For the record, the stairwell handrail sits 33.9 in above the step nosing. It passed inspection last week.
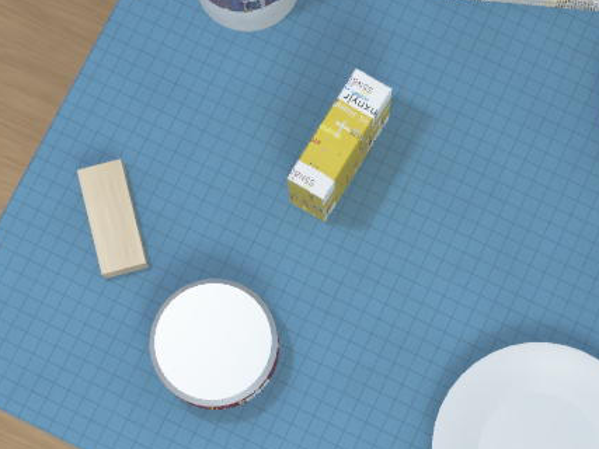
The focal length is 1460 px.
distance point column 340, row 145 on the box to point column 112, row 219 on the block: 6.7 in
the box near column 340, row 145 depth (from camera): 37.4 in
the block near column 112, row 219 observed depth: 39.5 in
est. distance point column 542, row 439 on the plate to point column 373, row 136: 9.3 in
